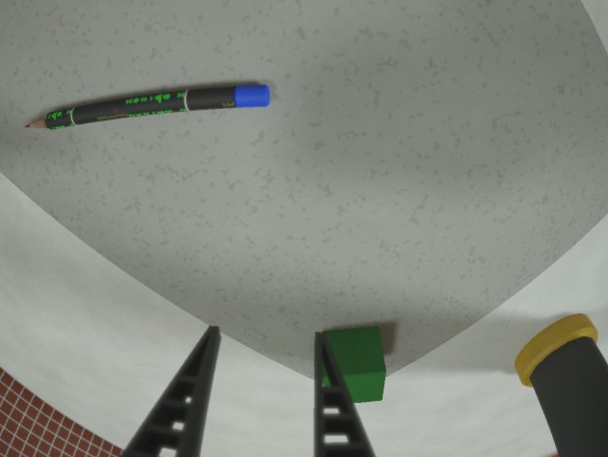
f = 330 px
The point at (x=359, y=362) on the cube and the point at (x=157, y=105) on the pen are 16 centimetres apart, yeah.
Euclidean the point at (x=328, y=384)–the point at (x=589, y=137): 19 centimetres
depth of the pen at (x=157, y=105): 12 centimetres
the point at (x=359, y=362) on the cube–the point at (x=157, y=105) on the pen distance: 16 centimetres
